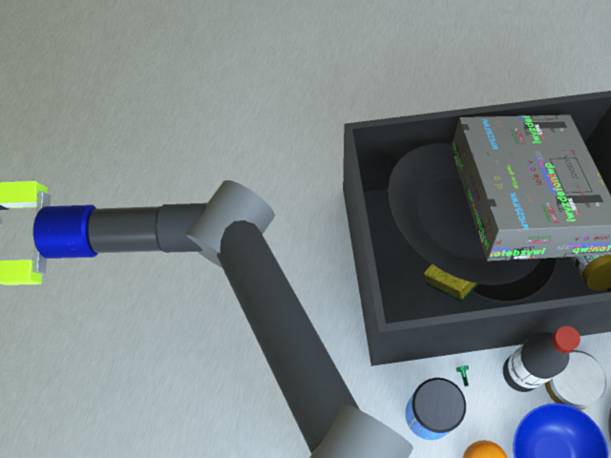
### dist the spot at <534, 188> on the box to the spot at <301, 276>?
Approximately 0.408m.

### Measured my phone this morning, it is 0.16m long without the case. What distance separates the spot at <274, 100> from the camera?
Approximately 1.267m.

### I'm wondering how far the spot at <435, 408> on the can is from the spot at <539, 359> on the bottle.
Approximately 0.153m.

